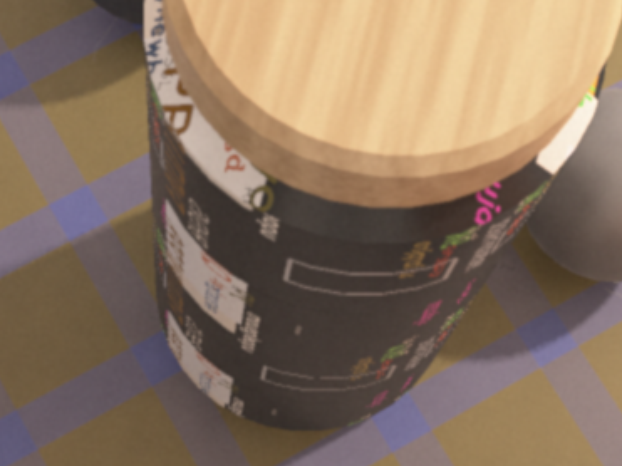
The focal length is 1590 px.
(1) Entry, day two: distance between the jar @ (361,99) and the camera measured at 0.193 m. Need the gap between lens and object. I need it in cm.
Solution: 19.3 cm.
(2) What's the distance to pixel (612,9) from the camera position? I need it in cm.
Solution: 20 cm.
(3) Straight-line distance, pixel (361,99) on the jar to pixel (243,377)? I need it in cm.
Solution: 11.7 cm.
